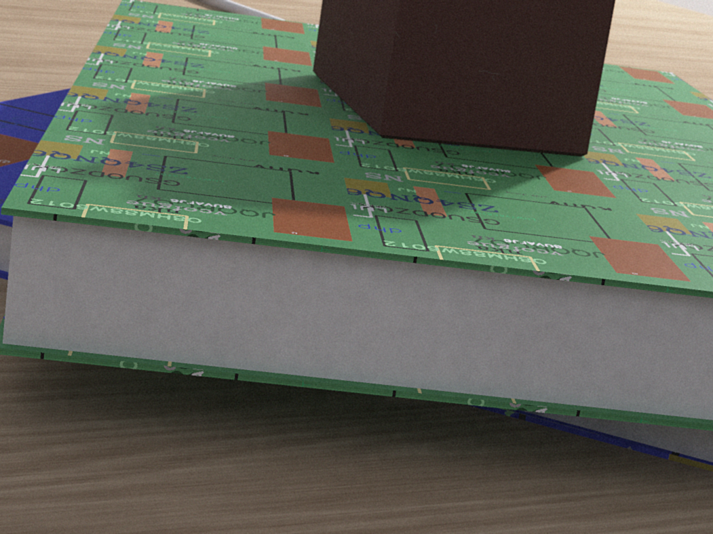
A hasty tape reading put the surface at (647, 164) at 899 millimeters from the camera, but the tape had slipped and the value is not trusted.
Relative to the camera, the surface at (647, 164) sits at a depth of 325 millimeters.
